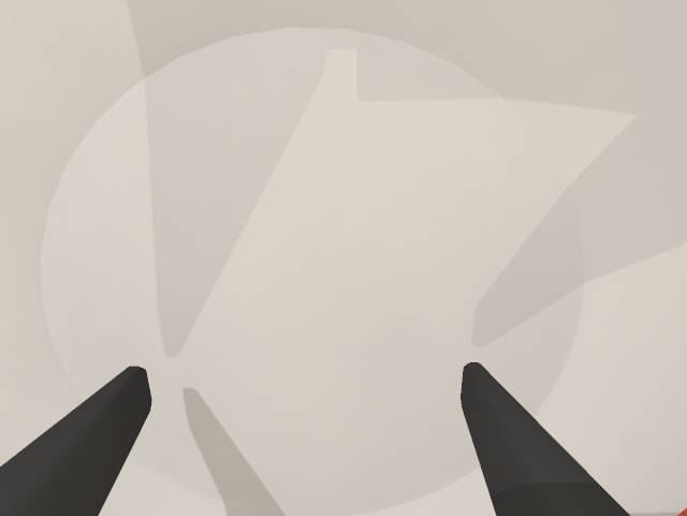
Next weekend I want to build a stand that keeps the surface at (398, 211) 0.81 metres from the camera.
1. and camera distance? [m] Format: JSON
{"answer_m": 0.12}
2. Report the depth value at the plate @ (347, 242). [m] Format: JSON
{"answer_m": 0.12}
